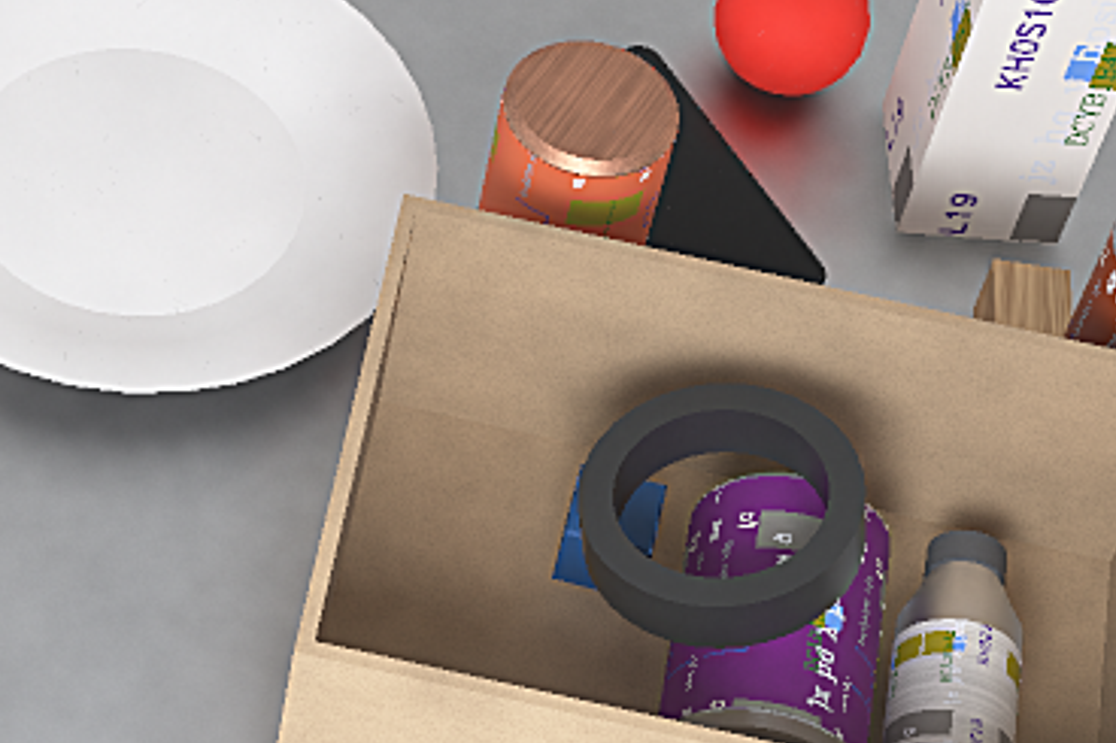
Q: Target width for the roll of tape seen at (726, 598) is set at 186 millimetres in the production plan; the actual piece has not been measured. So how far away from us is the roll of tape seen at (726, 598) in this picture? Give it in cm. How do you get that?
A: Physical size: about 10.0 cm
Opposite edges: (580, 533), (866, 497)
Apparent size = sqrt((866 - 580)^2 + (533 - 497)^2) = 288 px
Focal length: about 3430 px
Depth = focal length * physical size / apparent size = 3430 * 10.0 / 288 = 119.1 cm
